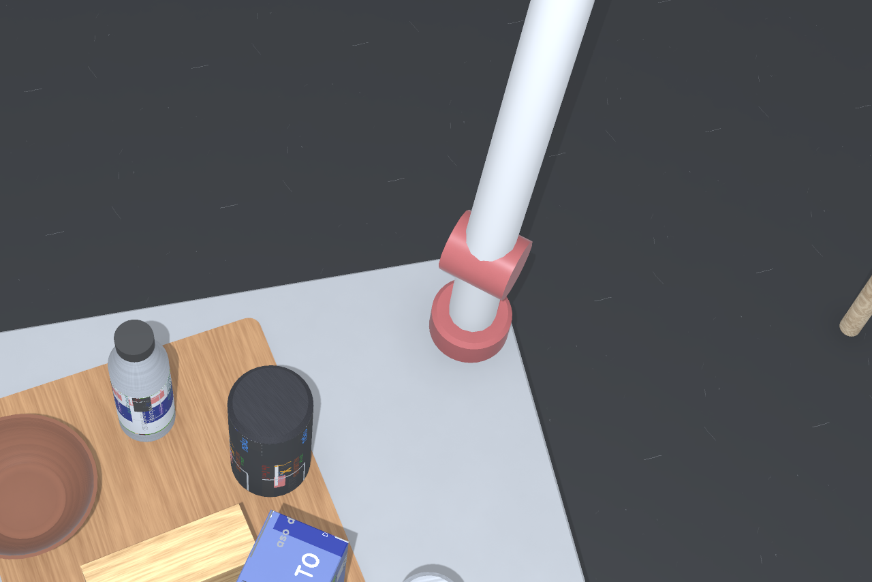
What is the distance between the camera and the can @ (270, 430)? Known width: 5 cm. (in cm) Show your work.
Actual size: about 5.0 cm, as given
Edges: (229, 431), (311, 431)
Apparent size = 311 - 229 = 82 px
Focal length: about 1650 px
Depth = focal length * actual size / apparent size = 1650 * 5.0 / 82 = 100.6 cm
